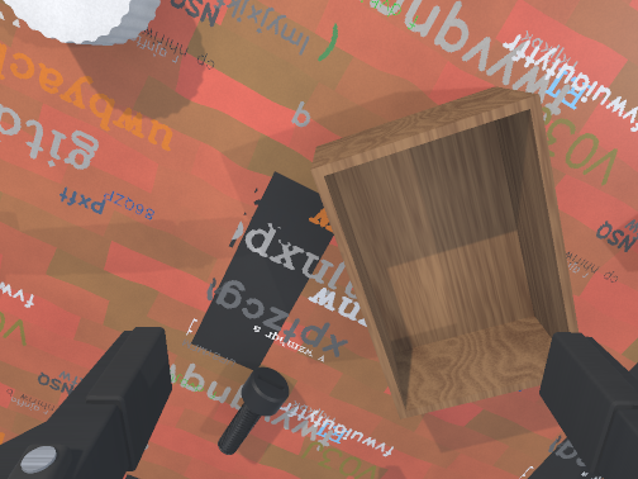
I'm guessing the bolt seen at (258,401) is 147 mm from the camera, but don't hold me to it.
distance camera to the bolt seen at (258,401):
223 mm
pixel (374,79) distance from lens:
183 mm
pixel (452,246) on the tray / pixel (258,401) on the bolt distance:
122 mm
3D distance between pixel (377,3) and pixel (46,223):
183 mm
